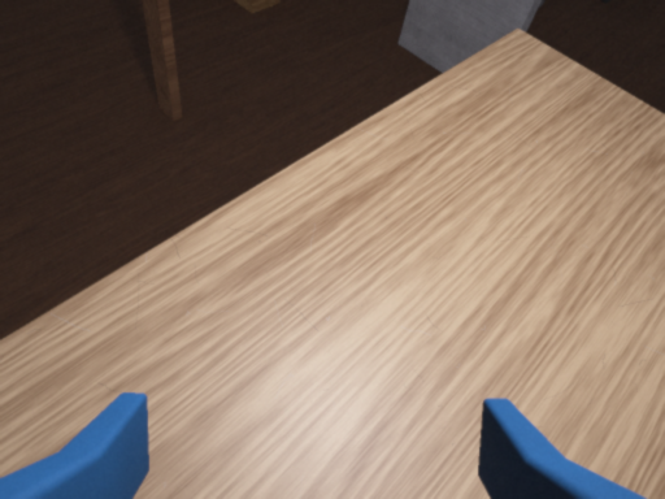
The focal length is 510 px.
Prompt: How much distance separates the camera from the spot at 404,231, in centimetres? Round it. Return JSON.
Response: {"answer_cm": 39}

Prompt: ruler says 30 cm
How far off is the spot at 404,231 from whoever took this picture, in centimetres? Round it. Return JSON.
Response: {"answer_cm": 30}

